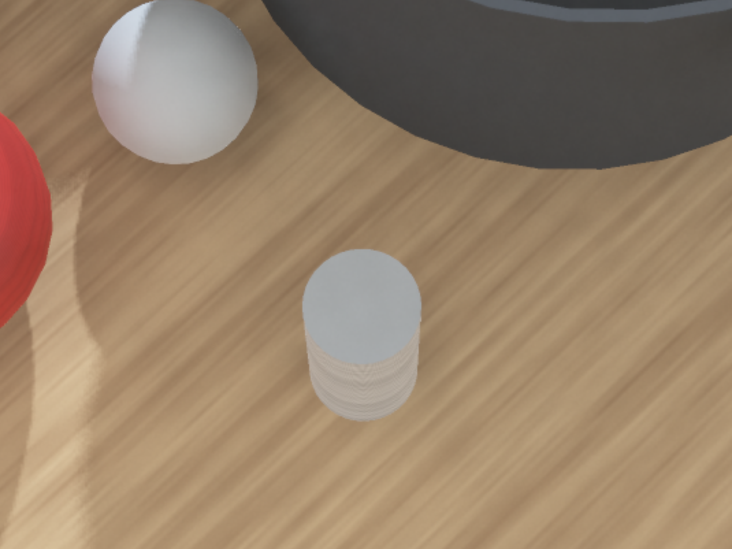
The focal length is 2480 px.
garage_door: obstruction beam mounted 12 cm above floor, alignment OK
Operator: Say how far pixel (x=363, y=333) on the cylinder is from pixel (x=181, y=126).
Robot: 8.2 cm
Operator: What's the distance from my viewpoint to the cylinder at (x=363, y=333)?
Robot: 58.1 cm
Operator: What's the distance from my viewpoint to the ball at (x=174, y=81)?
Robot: 62.1 cm
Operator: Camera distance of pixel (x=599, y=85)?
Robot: 58.9 cm
